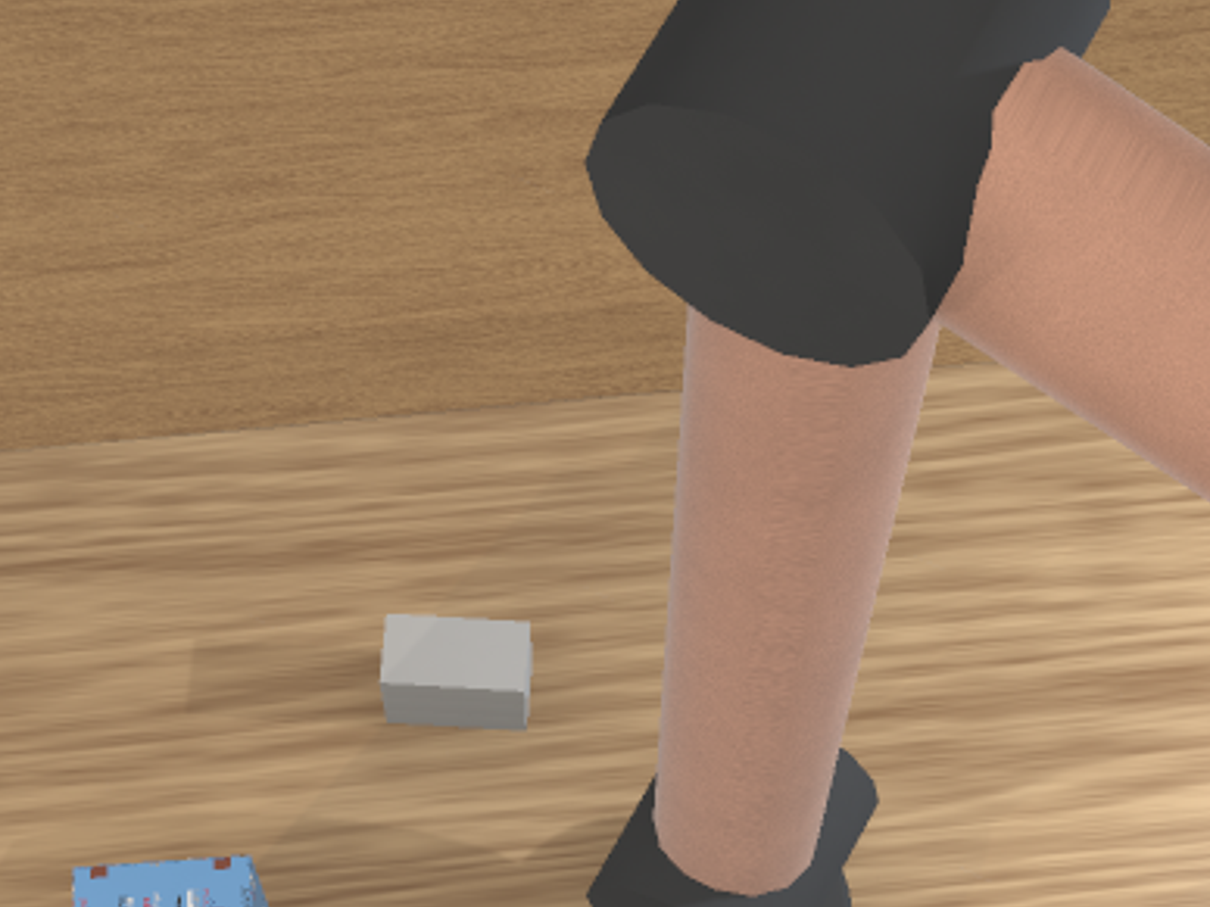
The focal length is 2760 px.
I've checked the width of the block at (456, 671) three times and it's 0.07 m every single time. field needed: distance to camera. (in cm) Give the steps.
Physical span ≈ 7.0 cm (given)
Opposite edges: (381, 667), (527, 676)
Apparent span = sqrt((527 - 381)^2 + (676 - 667)^2) = 146 px
Depth = focal length * physical span / apparent span = 2760 * 7.0 / 146 = 132.3 cm
